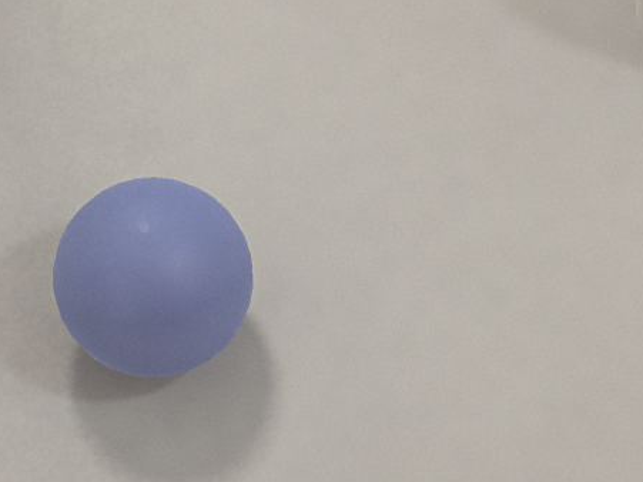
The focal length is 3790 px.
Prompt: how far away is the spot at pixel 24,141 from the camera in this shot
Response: 133 centimeters

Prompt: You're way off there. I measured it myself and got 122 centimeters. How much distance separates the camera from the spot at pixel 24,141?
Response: 122 centimeters

